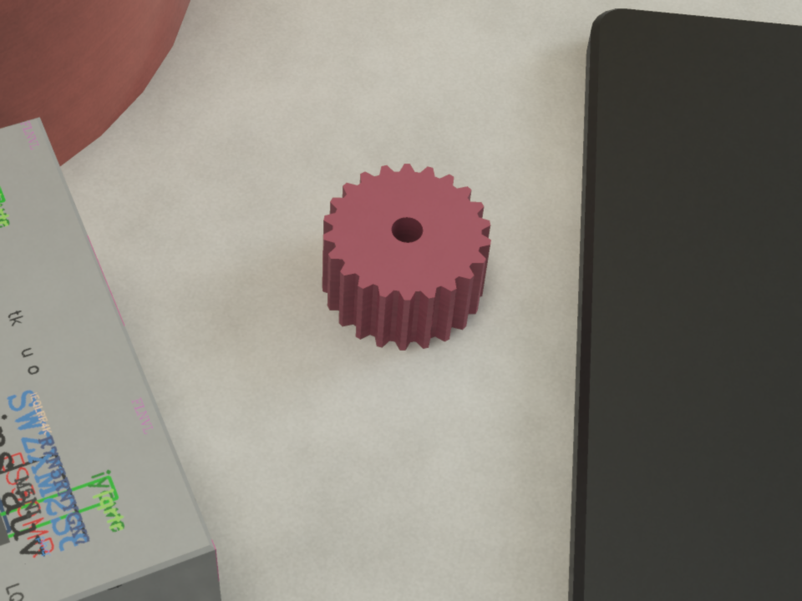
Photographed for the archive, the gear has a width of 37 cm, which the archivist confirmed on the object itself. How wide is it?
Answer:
That 37 cm doesn't fit this picture. I'd estimate 37 millimetres.
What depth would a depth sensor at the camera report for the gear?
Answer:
367 millimetres.
